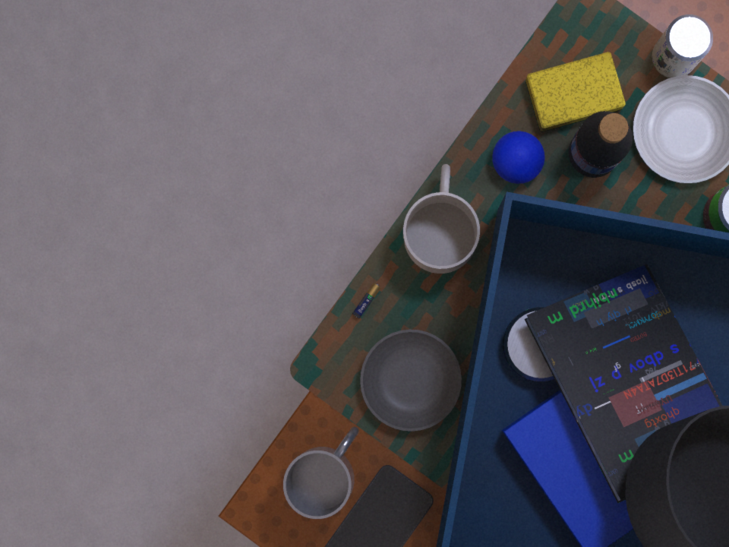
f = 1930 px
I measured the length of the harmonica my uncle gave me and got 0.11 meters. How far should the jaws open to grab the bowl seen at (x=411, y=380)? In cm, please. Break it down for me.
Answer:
Distance ≈ 221.7 cm
Edge pixels: (366, 402), (456, 357)
Size in pixels = sqrt((456 - 366)^2 + (402 - 357)^2) = 101 px
True size = distance * size in pixels / focal length = 221.7 * 101 / 1930 = 11.6 cm
